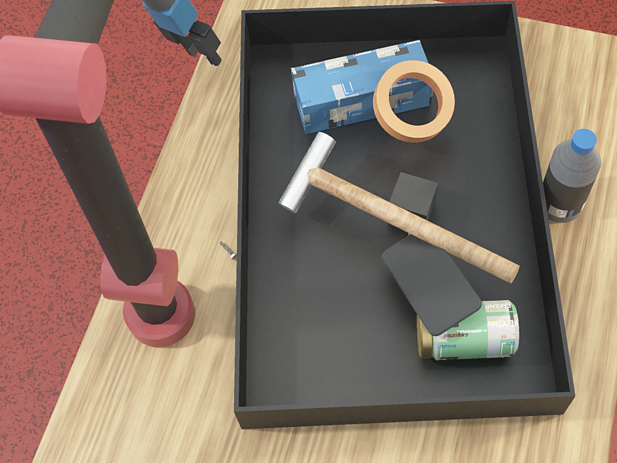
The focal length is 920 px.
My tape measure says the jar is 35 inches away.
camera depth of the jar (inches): 35
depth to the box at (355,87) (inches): 40.1
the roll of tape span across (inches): 3.4
